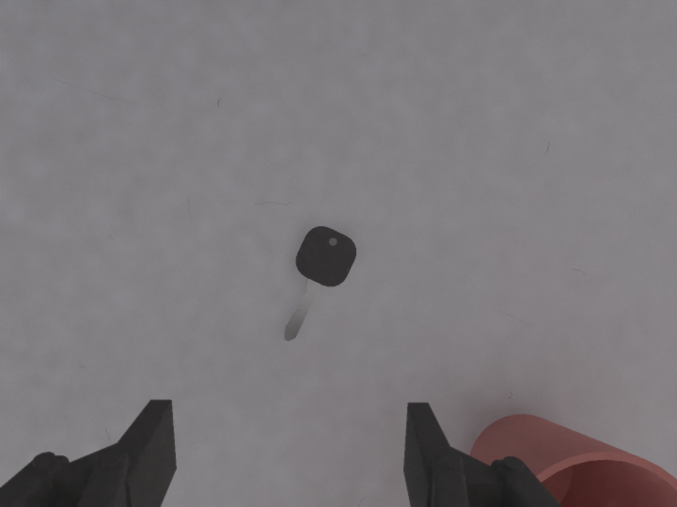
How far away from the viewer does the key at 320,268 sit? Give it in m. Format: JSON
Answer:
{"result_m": 0.271}
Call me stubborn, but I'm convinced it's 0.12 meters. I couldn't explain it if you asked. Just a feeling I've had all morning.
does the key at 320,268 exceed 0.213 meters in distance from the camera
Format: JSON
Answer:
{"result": true}
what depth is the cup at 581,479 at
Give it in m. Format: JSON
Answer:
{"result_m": 0.267}
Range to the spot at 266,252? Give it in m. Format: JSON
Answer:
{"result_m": 0.274}
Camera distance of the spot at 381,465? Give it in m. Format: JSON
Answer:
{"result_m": 0.277}
